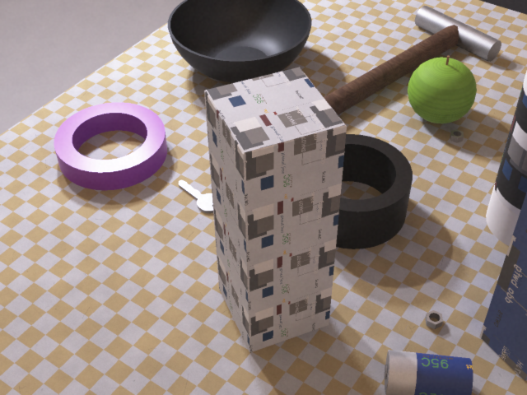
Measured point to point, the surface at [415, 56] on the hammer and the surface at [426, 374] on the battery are 43.2 cm apart.
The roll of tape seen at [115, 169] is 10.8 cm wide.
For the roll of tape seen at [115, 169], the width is 10.8 cm.
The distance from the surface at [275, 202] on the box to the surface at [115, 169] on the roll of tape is 27.6 cm.
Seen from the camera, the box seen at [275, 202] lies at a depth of 49.2 cm.
